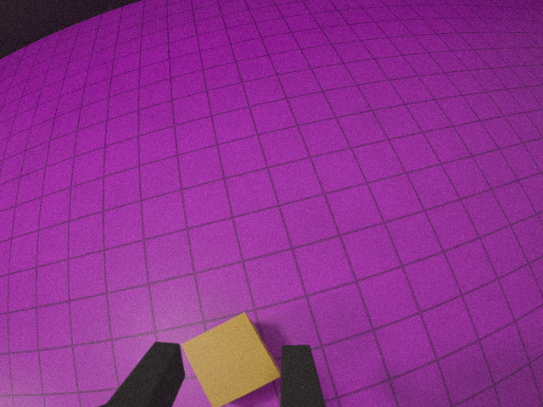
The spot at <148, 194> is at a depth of 24.9 cm.
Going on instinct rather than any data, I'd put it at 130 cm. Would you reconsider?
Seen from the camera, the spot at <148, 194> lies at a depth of 24.9 cm.
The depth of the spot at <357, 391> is 17.6 cm.
